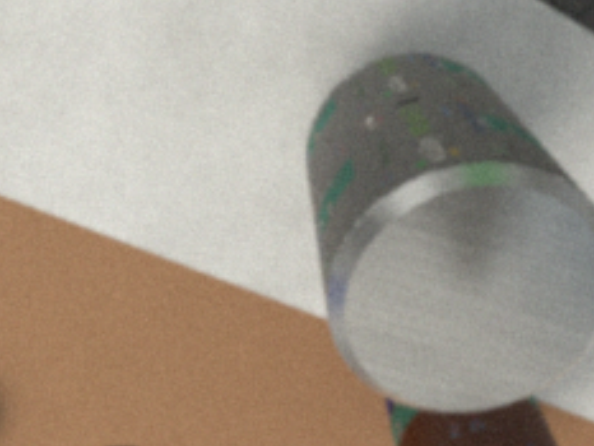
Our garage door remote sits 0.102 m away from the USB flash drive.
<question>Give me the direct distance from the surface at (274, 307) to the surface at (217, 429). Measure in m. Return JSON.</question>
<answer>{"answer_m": 0.068}</answer>
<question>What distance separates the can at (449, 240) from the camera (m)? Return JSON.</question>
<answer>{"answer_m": 0.195}</answer>
